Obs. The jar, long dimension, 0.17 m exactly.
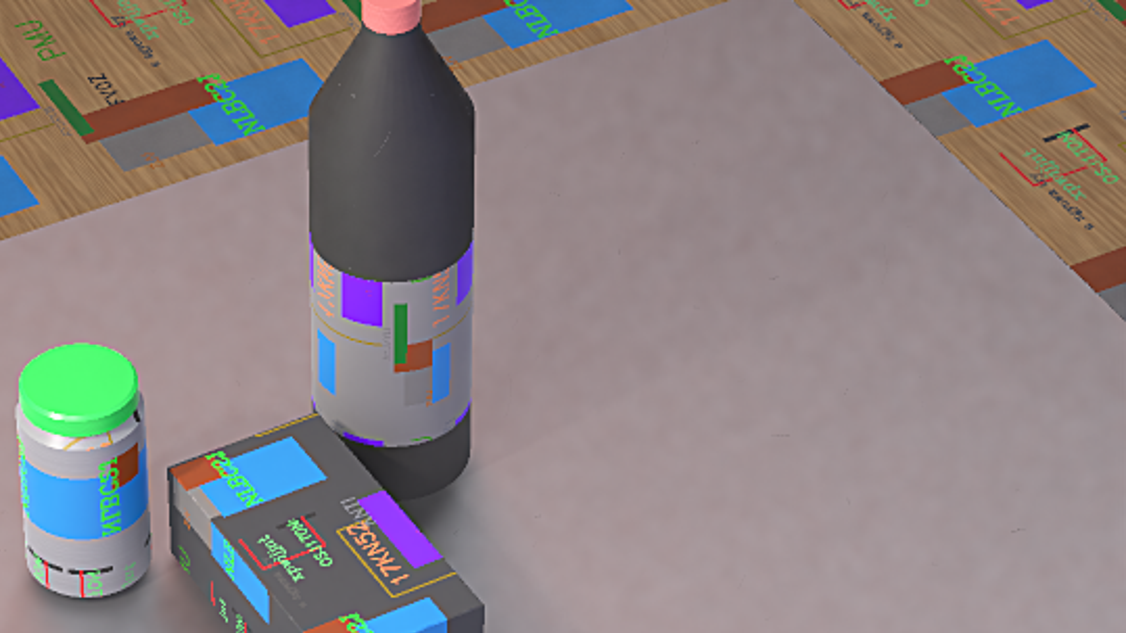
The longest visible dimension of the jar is 0.17 m.
